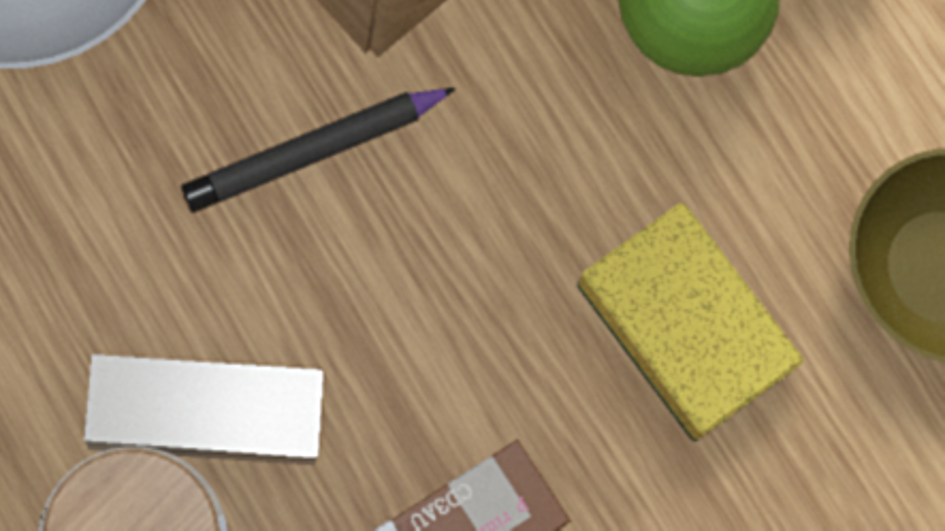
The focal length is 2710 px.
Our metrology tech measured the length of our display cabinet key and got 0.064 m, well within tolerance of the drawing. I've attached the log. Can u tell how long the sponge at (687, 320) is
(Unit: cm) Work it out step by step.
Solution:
Distance ≈ 130.4 cm
Endpoints: (627, 239), (750, 402)
Size in the image = sqrt((750 - 627)^2 + (402 - 239)^2) = 204 px
Actual size = distance * size in the image / focal length = 130.4 * 204 / 2710 = 9.8 cm
